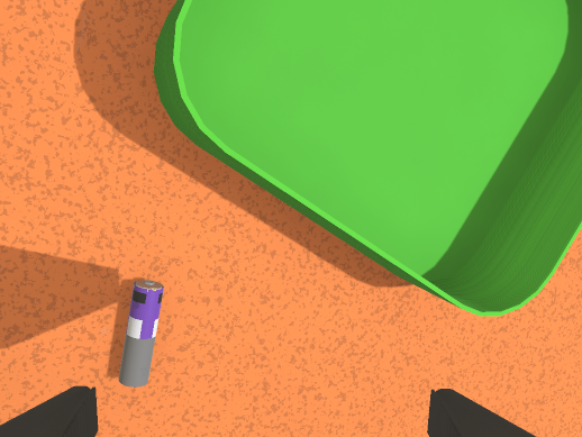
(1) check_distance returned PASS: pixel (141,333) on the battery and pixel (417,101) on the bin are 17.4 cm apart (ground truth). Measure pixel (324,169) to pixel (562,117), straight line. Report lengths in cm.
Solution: 14.9 cm
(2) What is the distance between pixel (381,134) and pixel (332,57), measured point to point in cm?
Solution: 4.5 cm
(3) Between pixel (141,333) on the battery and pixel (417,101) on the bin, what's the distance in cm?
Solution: 17.4 cm
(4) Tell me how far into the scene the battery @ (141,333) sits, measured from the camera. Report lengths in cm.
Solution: 22.3 cm
